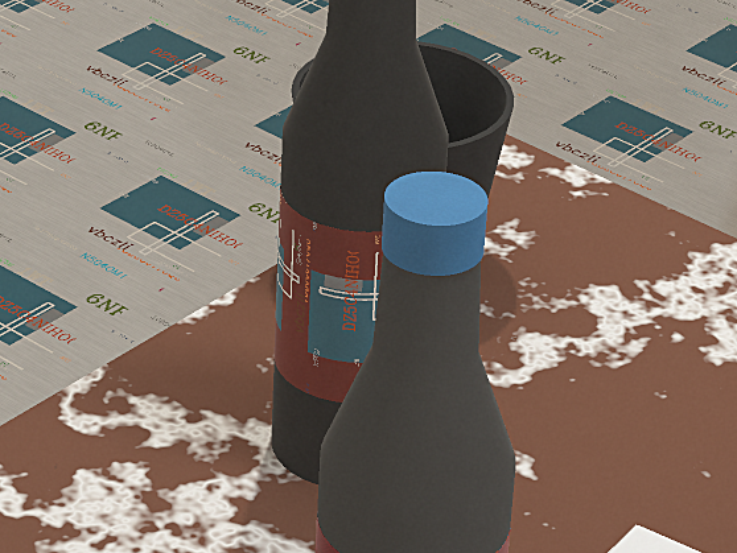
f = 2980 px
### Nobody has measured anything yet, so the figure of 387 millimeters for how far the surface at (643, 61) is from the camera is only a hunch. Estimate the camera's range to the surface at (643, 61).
3042 millimeters

